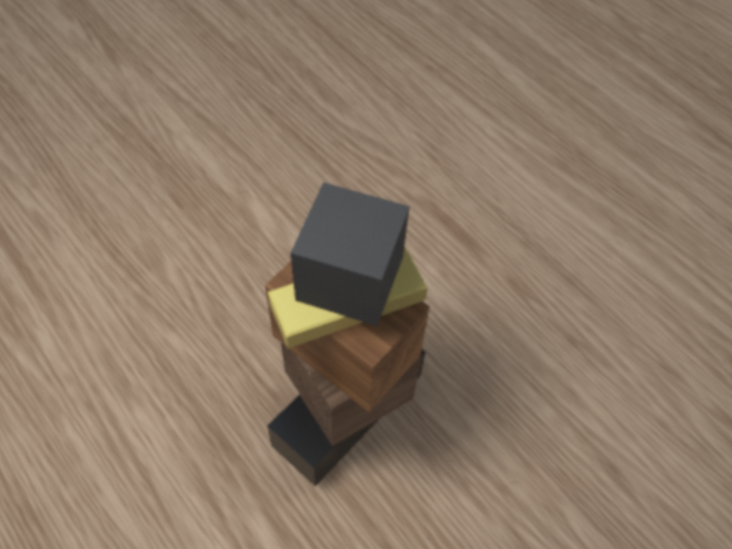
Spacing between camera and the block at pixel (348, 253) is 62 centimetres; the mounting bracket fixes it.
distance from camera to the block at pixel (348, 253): 62 centimetres
